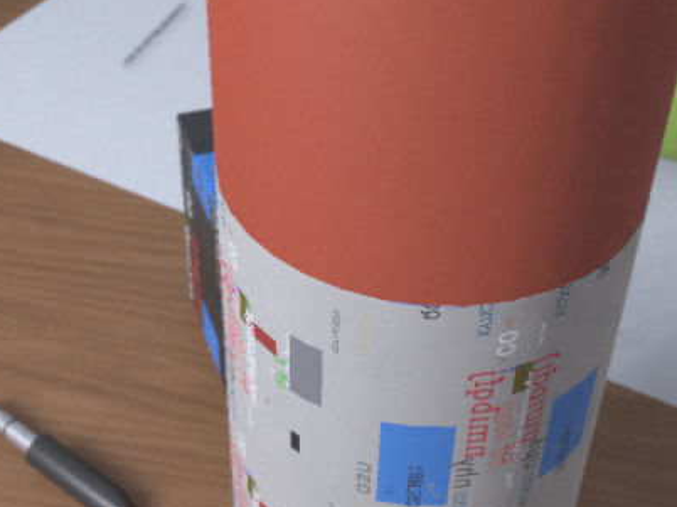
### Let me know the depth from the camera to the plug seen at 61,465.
About 0.379 m.

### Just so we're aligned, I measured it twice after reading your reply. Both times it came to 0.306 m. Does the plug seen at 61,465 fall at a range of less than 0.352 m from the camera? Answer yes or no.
Yes.

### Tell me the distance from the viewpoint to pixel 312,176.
About 0.173 m.

